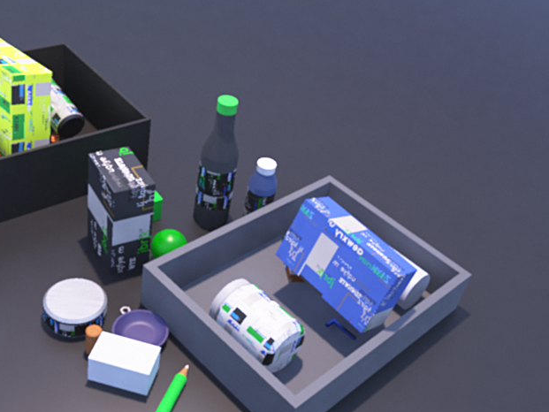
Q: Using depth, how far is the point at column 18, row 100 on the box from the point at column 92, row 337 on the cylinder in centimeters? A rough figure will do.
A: 41
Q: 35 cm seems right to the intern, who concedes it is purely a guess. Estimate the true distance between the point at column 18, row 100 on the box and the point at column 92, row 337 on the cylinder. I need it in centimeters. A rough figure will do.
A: 41
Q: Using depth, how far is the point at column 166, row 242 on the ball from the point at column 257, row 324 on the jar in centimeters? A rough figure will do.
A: 22
